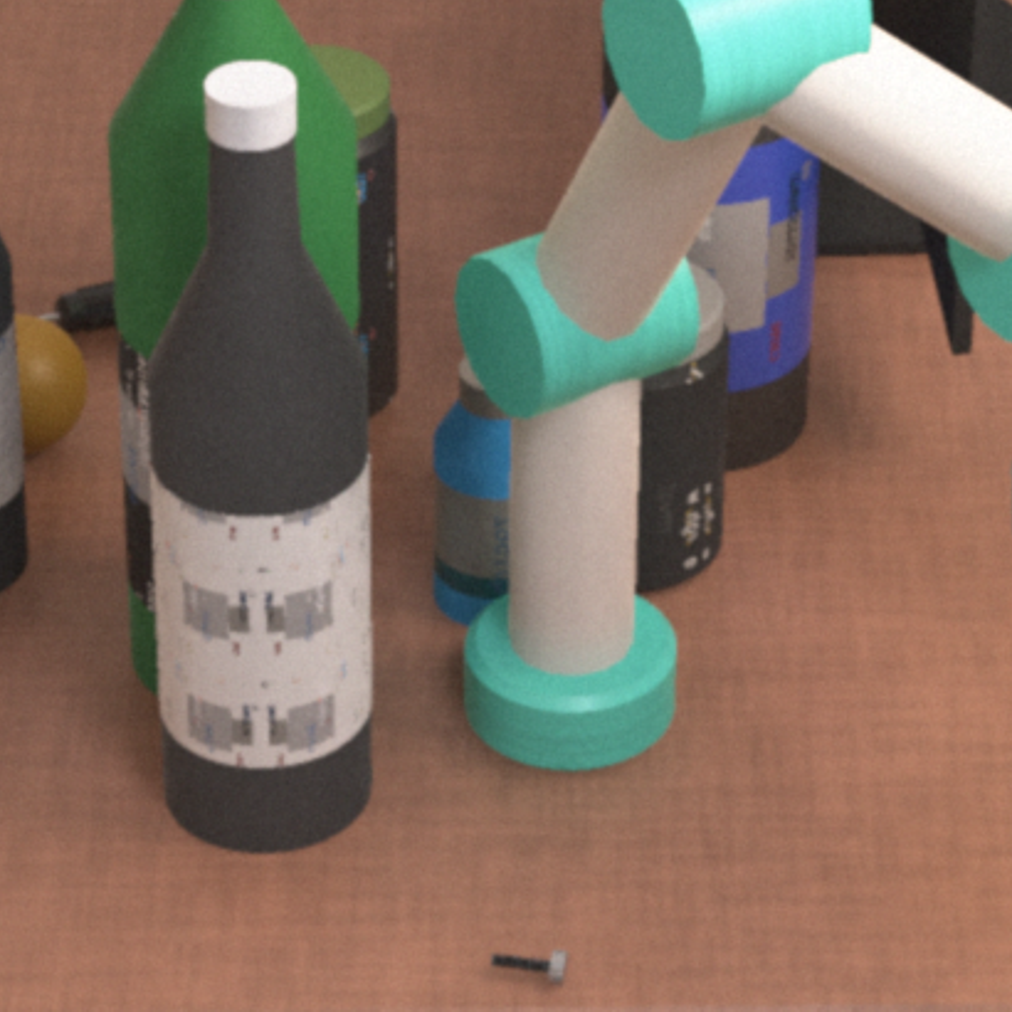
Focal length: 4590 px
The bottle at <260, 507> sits 1.57 meters from the camera.
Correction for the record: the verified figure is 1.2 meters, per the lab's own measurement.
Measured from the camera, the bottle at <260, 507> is 1.2 meters away.
